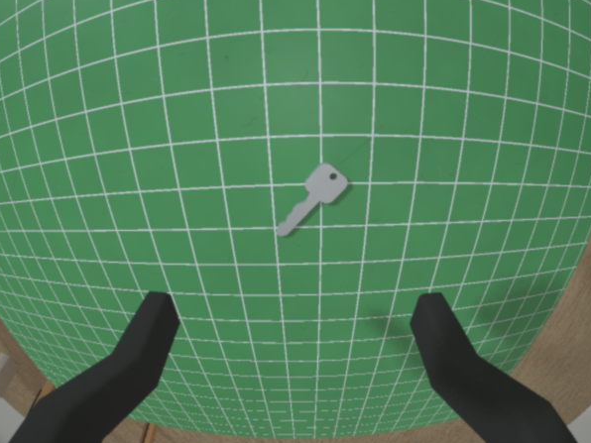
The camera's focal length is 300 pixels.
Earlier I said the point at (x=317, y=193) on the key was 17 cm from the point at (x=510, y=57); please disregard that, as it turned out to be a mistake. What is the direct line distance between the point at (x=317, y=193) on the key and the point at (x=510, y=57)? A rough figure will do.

around 14 cm

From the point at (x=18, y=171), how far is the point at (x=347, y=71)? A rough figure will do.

around 23 cm

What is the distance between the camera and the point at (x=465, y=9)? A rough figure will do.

around 11 cm

